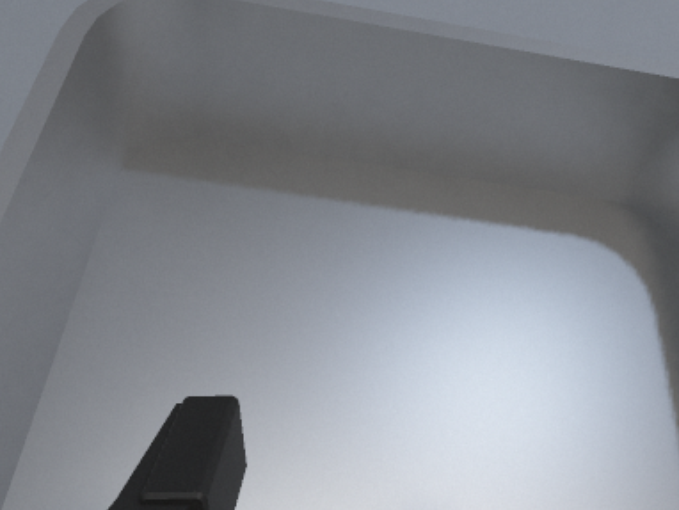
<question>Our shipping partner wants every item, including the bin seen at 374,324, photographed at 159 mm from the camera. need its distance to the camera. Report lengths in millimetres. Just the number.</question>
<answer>193</answer>
